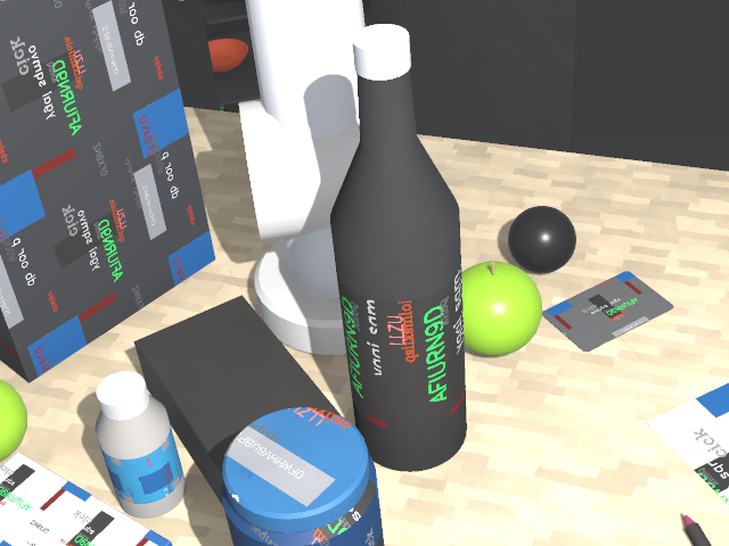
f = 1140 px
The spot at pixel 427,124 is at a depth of 2.17 m.
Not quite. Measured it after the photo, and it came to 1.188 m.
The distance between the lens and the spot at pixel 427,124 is 1.188 m.
